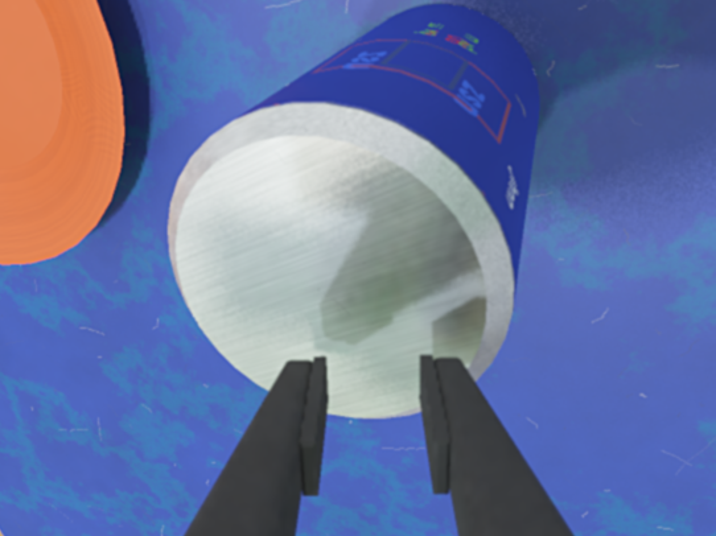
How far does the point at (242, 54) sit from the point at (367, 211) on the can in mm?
147 millimetres
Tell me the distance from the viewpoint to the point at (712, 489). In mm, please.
258 millimetres
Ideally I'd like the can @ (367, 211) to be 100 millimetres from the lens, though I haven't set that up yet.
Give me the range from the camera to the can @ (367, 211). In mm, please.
99 millimetres
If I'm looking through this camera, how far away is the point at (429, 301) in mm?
104 millimetres
